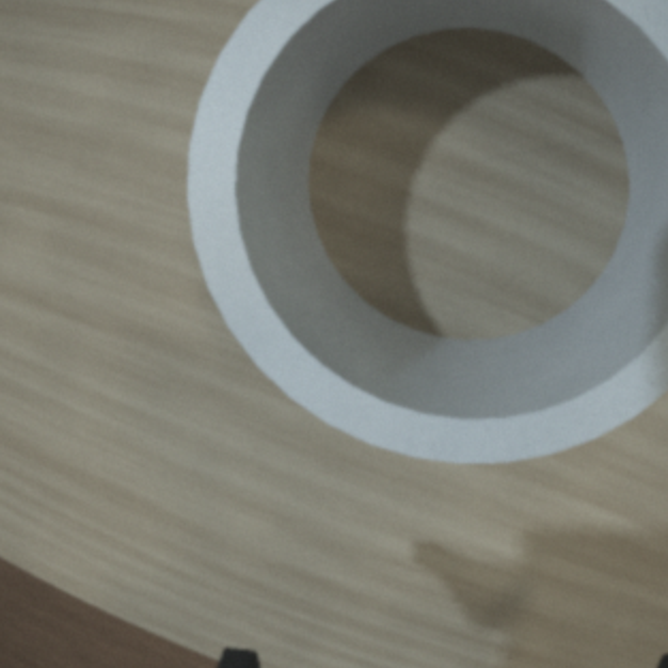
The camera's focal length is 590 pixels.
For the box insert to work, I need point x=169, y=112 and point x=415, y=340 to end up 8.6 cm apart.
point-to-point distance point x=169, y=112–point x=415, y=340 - 8.5 cm
